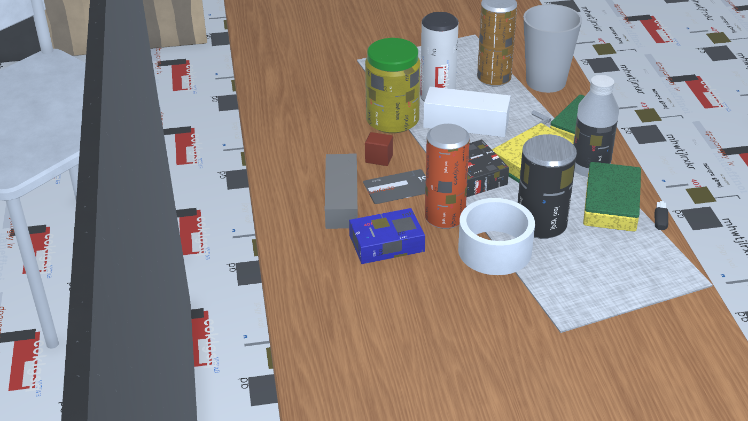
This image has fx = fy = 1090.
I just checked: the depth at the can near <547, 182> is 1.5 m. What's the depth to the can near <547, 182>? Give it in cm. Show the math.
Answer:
Distance = 150.0 cm (from the question)
There's nothing to calculate: the depth is 150.0 cm.
